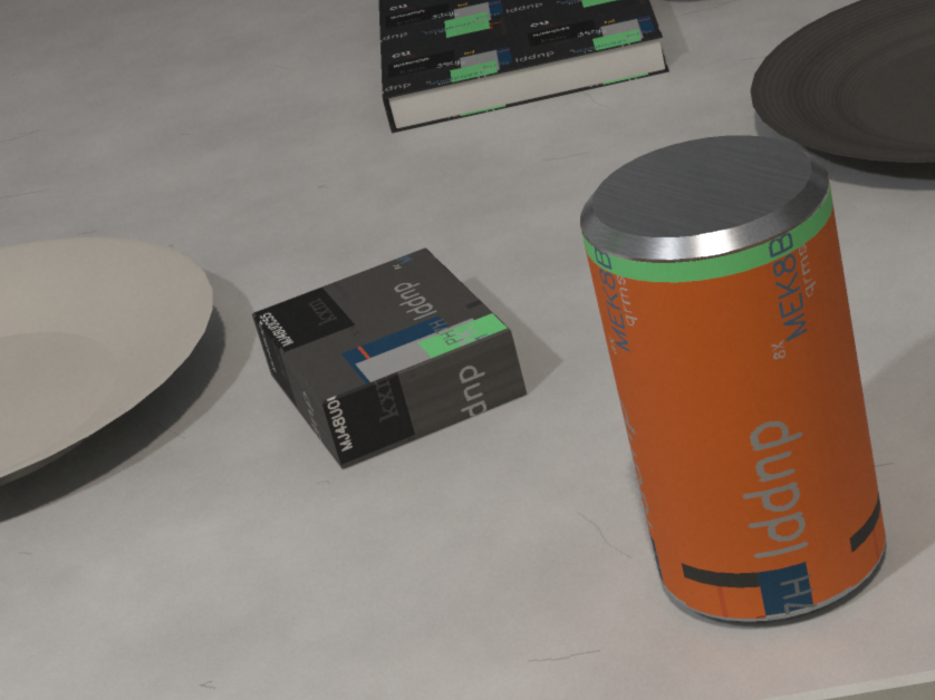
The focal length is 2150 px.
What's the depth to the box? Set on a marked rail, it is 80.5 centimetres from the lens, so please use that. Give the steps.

Depth ≈ 80.5 cm (from the question)
So the depth is 80.5 cm.
